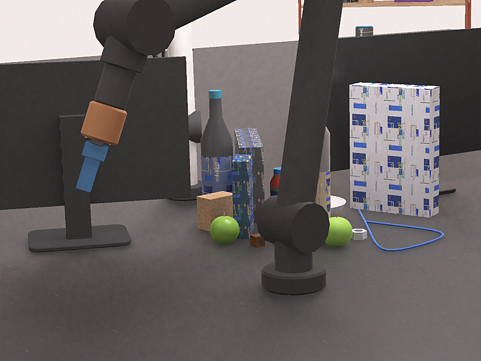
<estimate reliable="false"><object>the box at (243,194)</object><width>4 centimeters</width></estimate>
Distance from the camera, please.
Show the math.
True size: about 4.4 cm
Endpoints: (232, 196), (252, 196)
Size in the image = 252 - 232 = 20 px
Focal length: about 1120 px
Distance = focal length * true size / size in the image = 1120 * 4.4 / 20 = 246.4 cm
